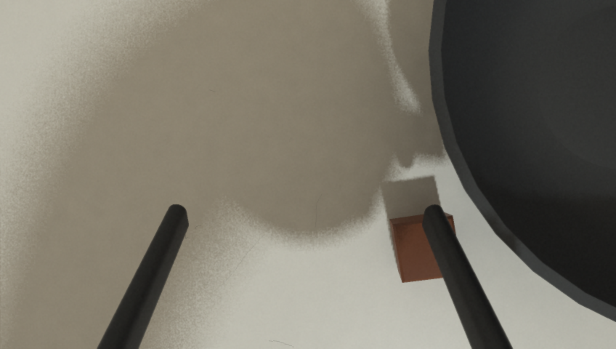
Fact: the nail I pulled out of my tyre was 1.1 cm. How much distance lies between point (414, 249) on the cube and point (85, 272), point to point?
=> 13.1 cm
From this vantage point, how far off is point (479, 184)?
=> 11.1 cm
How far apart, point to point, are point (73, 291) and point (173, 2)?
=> 12.4 cm
